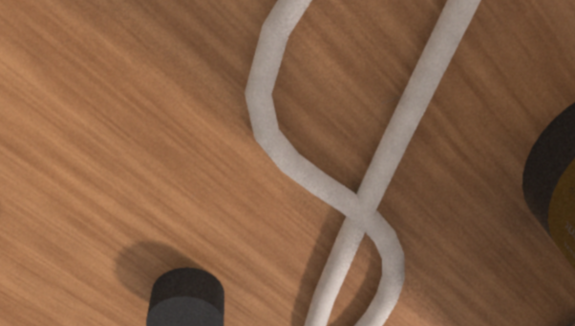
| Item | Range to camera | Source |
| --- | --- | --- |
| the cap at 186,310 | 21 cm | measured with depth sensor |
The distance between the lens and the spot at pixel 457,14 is 17 cm.
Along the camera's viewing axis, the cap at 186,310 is 21 cm out.
